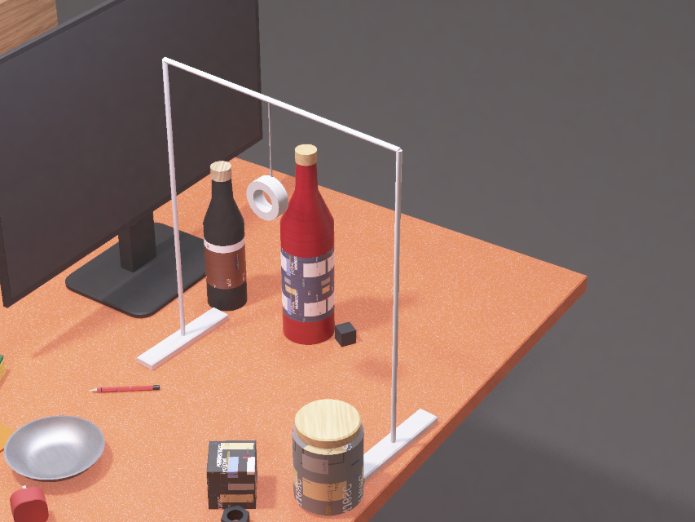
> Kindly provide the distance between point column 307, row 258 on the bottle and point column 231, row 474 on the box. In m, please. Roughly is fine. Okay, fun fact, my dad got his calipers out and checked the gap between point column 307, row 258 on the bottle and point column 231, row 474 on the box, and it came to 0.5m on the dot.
0.5
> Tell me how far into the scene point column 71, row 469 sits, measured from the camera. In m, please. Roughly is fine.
2.8
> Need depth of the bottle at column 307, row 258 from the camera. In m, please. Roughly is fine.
3
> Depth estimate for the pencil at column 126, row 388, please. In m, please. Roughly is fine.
3
